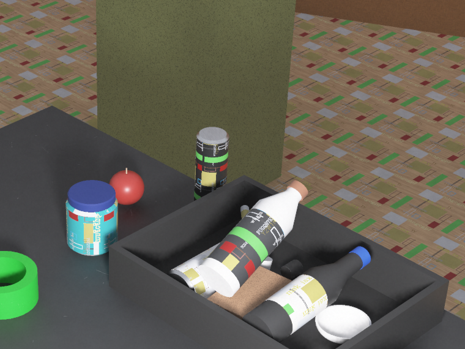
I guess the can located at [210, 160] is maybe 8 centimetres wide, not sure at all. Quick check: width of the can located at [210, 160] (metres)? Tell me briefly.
Just about 0.05 m.
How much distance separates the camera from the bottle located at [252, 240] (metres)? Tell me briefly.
I'd estimate 1.85 m.
